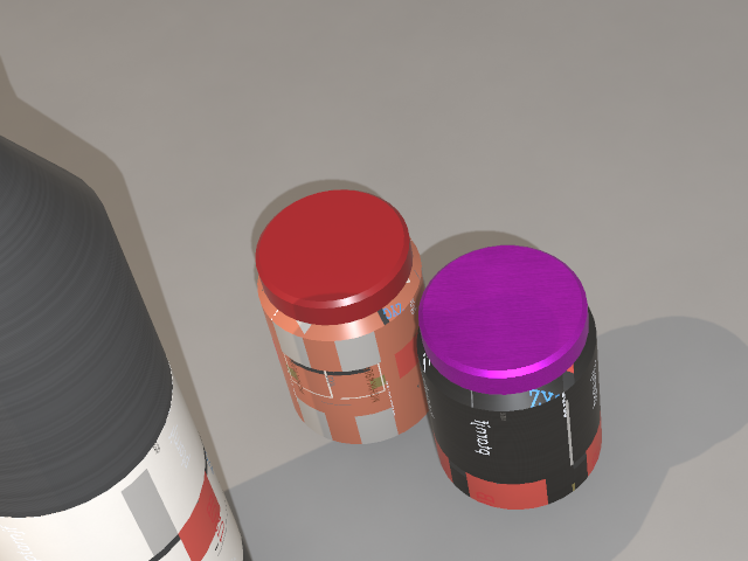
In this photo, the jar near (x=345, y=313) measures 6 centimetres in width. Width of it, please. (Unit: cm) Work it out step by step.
Real size = 6.0 cm (from the question)
Answer: 6.0 cm
